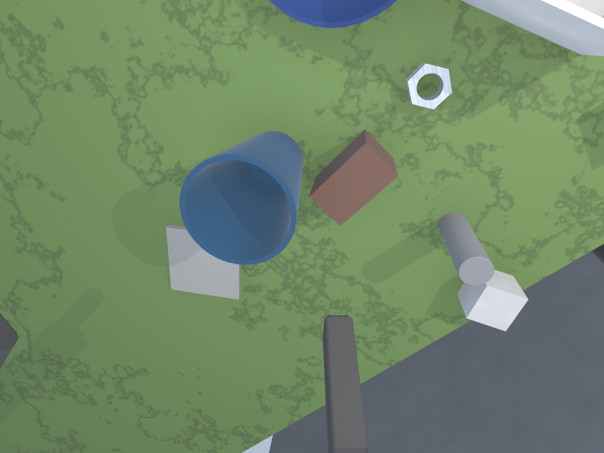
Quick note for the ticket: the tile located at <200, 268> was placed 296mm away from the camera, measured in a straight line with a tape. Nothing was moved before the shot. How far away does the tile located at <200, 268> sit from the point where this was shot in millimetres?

296mm

